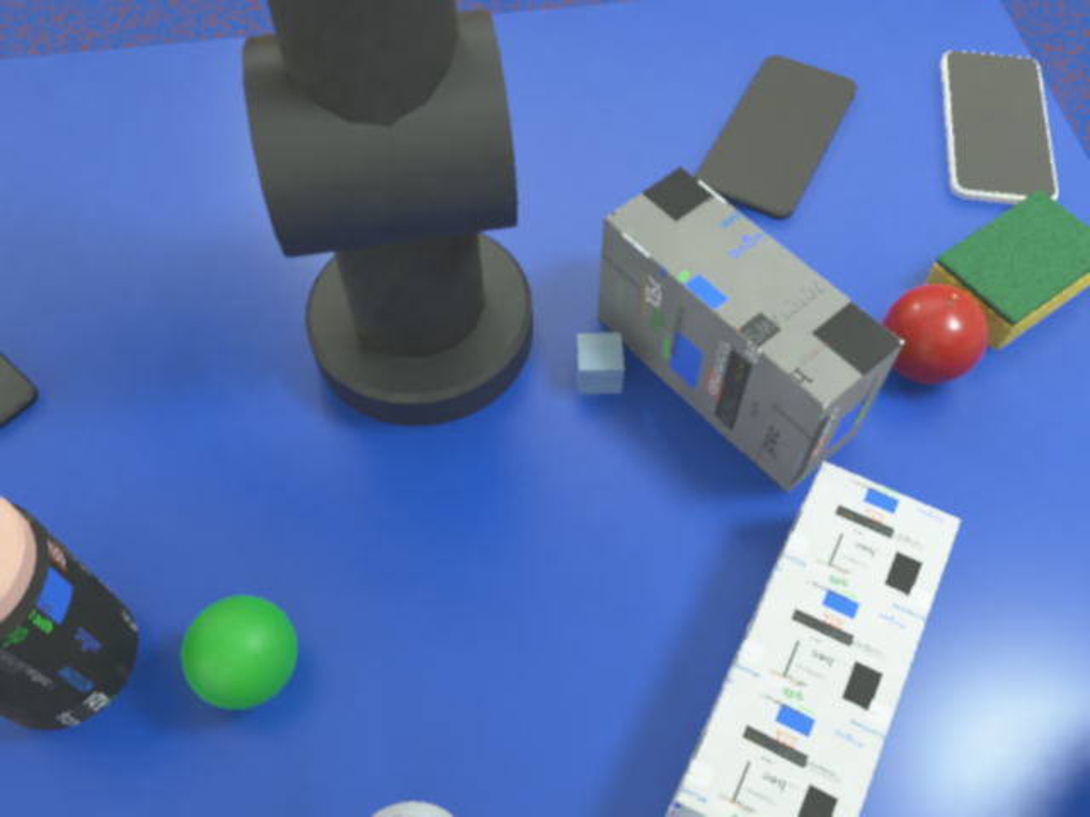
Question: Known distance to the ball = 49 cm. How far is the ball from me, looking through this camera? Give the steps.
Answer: Distance: about 49.0 cm (from the question)
There's nothing to calculate: the depth is 49.0 cm.
